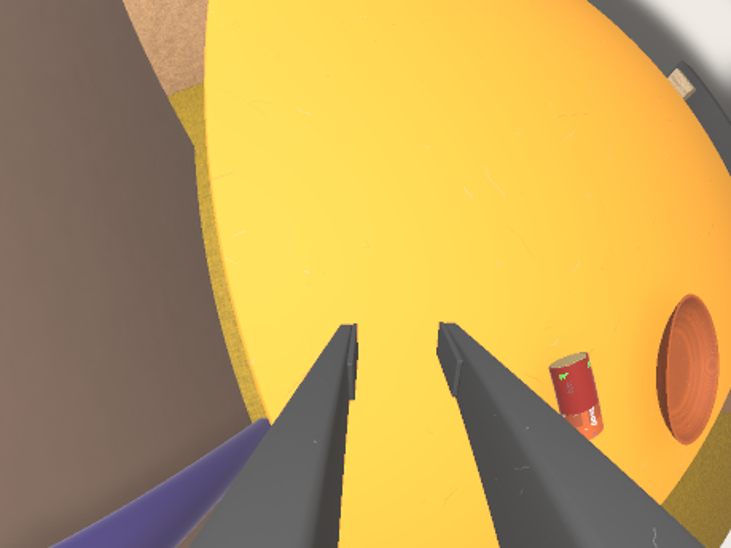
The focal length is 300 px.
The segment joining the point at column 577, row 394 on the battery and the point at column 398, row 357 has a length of 10 cm.
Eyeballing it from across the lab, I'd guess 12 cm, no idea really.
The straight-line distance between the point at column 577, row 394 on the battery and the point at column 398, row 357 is 10 cm.
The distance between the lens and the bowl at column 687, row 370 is 16 cm.
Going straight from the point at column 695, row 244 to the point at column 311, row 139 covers 44 cm.
